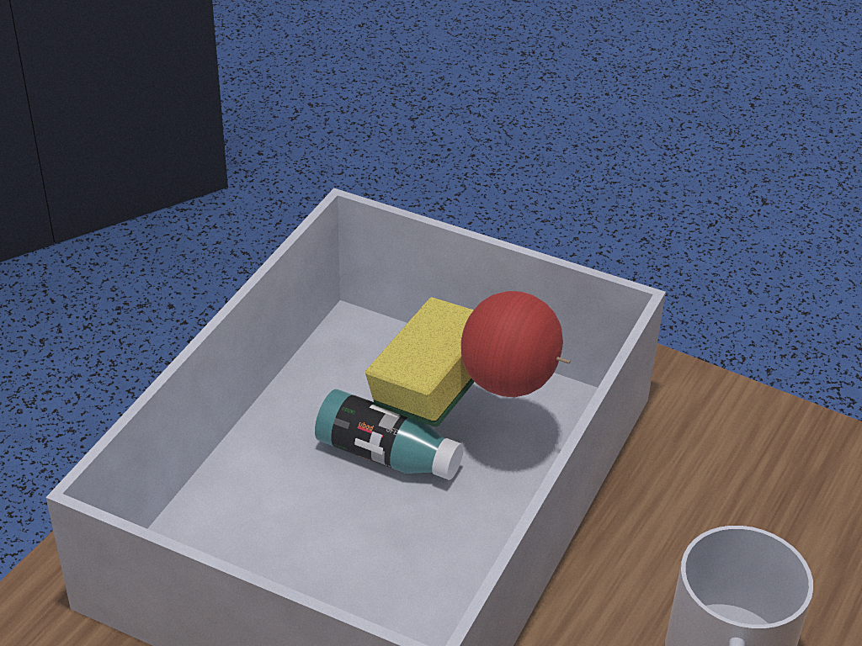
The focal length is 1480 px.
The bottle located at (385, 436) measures 4.2 cm across.
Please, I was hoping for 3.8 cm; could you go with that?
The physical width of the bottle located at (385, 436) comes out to 4.2 cm.
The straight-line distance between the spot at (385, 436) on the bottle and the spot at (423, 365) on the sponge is 6.5 cm.
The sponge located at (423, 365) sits 114.1 cm from the camera.
